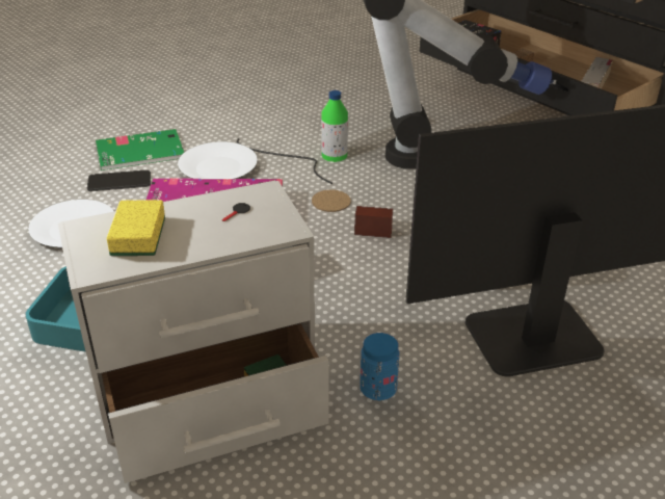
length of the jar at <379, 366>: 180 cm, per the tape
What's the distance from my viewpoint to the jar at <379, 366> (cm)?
131 cm
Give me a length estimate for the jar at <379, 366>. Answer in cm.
About 11 cm, going by the photo. Is 180 cm a typo?
